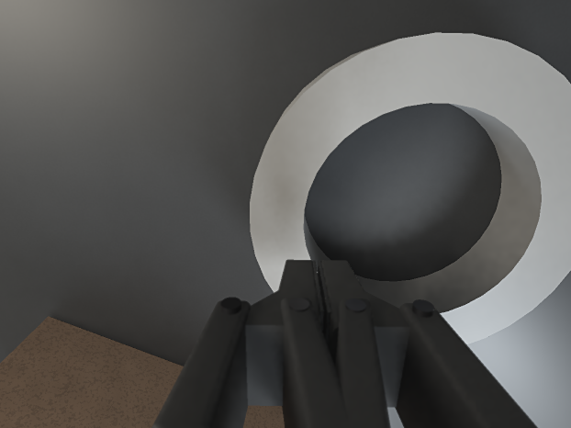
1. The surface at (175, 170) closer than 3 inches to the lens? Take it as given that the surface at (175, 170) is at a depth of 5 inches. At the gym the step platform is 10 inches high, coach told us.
no
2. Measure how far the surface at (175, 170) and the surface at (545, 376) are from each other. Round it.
7 inches
